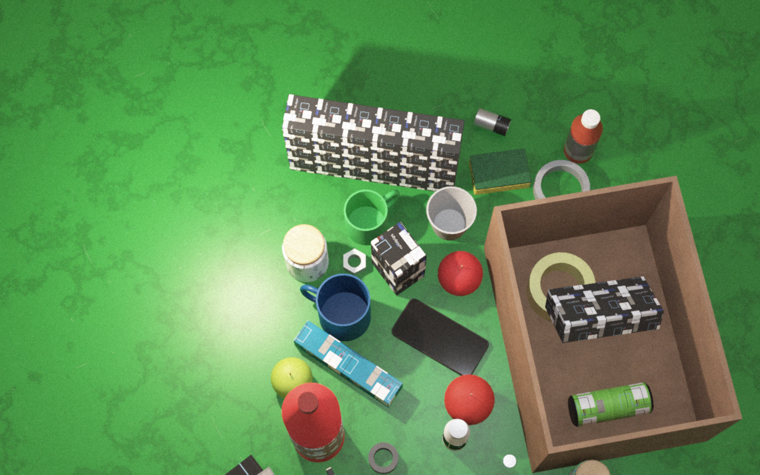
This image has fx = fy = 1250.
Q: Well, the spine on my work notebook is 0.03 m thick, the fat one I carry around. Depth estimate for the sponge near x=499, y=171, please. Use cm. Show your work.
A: Actual size ≈ 7.1 cm
Endpoints: (497, 152), (502, 190)
Apparent size = √((502 − 497)² + (190 − 152)²) = 38 px
Depth = focal length × actual size / apparent size = 1250 × 7.1 / 38 = 233.6 cm
